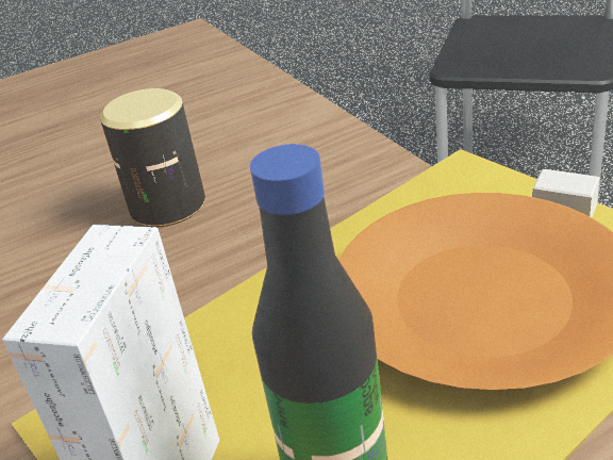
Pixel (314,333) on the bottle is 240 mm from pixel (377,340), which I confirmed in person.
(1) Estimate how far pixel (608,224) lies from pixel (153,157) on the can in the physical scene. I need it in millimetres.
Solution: 483 mm
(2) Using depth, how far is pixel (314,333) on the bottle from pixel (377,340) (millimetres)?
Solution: 240 mm
